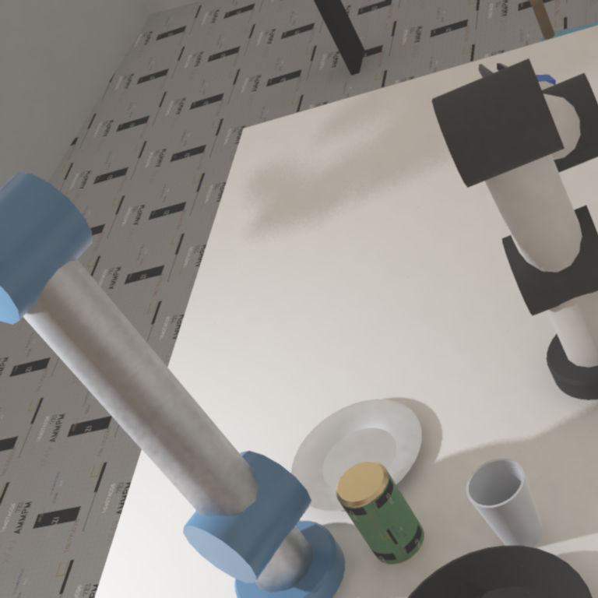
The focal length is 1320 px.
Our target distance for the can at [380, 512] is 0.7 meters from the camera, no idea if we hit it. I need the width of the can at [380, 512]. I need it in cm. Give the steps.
Depth: about 153.1 cm
Edges: (357, 528), (403, 497)
Apparent span = sqrt((403 - 357)^2 + (528 - 497)^2) = 55 px
Physical span = depth * apparent span / focal length = 153.1 * 55 / 1320 = 6.4 cm
